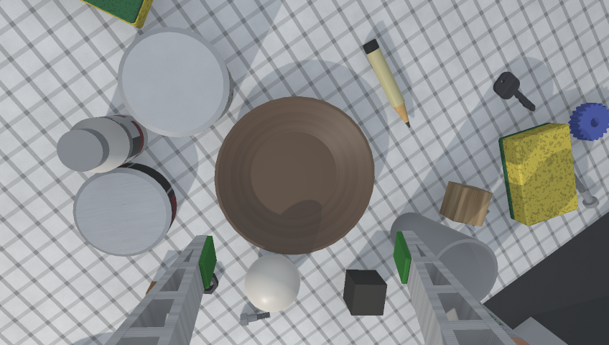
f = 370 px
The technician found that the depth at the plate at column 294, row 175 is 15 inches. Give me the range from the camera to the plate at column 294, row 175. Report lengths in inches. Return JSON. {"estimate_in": 15}
